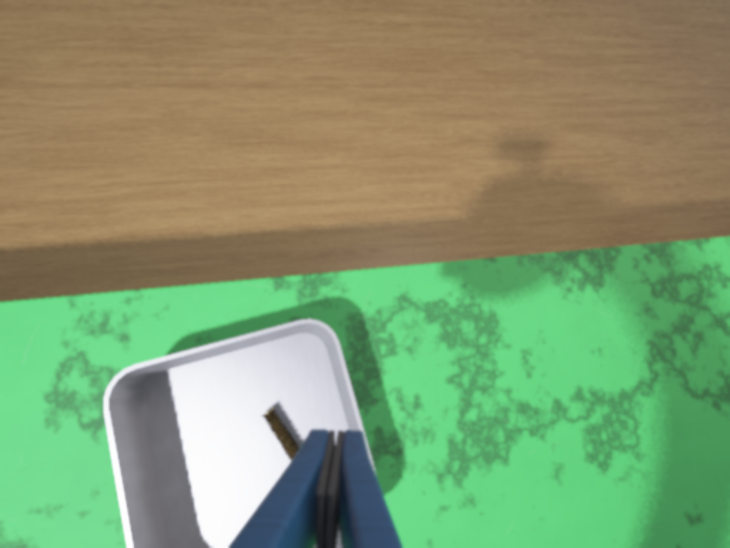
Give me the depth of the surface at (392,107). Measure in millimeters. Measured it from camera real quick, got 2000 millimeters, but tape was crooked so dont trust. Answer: 1579 millimeters.
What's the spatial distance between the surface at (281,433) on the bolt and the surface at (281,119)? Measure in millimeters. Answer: 1284 millimeters.
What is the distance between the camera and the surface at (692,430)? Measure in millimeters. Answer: 525 millimeters.
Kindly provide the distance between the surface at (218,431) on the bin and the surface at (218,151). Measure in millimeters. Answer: 1183 millimeters.
